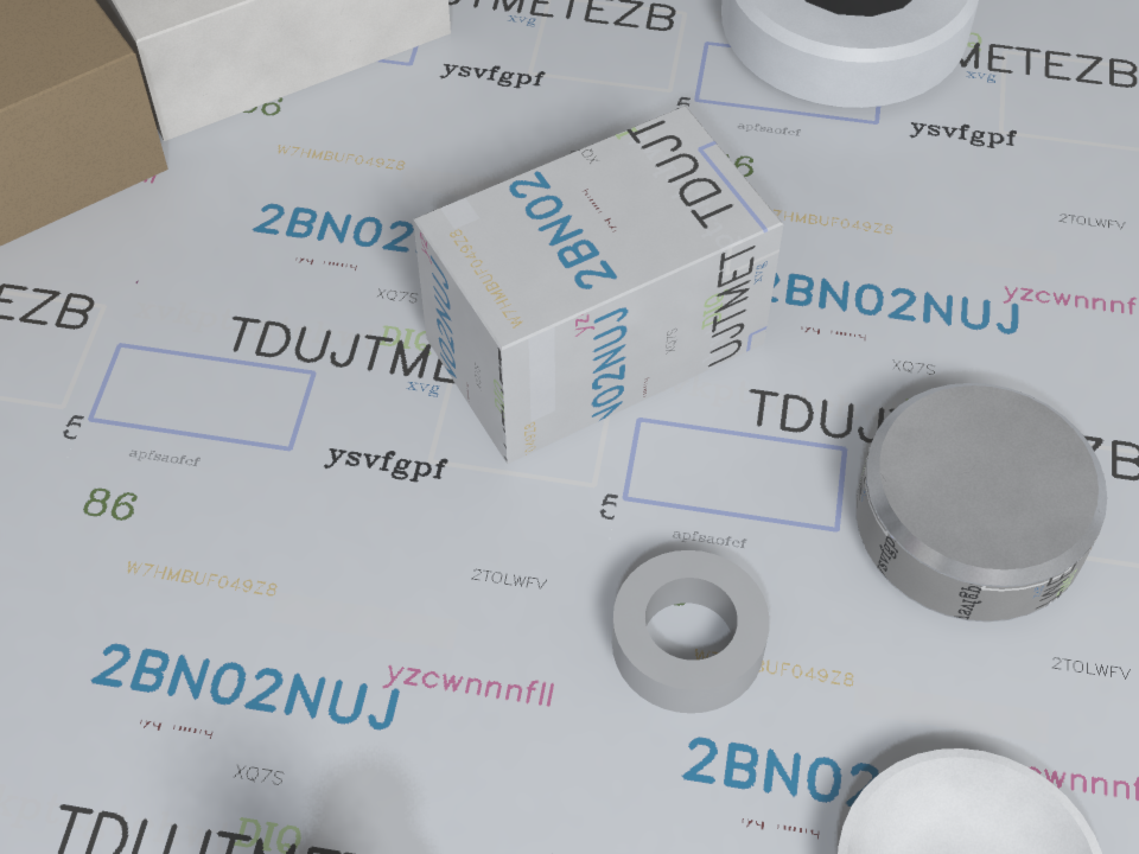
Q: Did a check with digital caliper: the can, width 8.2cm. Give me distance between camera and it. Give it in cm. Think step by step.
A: True size ≈ 8.2 cm (as stated)
Opposite edges: (868, 457), (1091, 547)
Size in pixels = √((1091 − 868)² + (547 − 457)²) = 240 px
Focal length ≈ 1700 px
Distance from the camera = focal length × true size / size in pixels = 1700 × 8.2 / 240 = 58.1 cm
